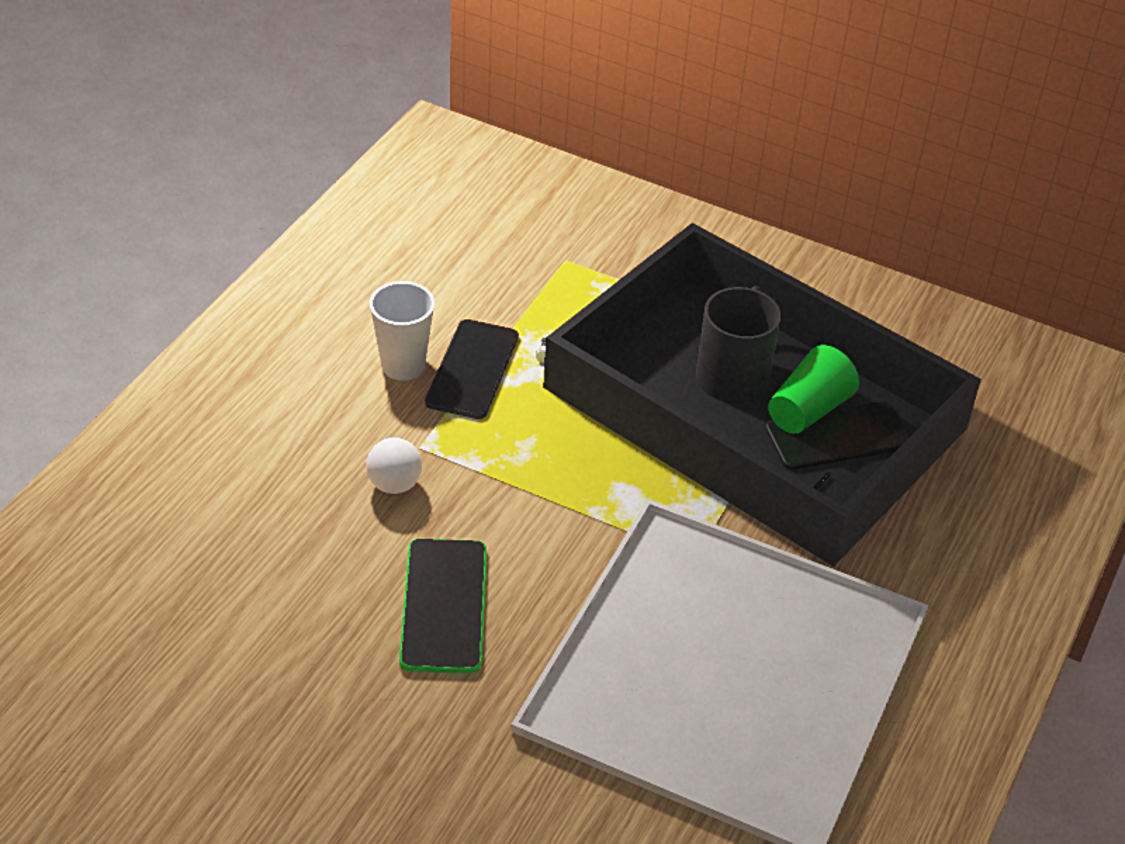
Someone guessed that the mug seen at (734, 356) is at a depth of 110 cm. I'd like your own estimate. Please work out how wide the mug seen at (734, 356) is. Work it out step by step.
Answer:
Distance from the camera: about 196.4 cm
Opposite edges: (701, 337), (773, 349)
Span in pixels = sqrt((773 - 701)^2 + (349 - 337)^2) = 73 px
Focal length: about 1850 px
True span = distance from the camera * span in pixels / focal length = 196.4 * 73 / 1850 = 7.7 cm
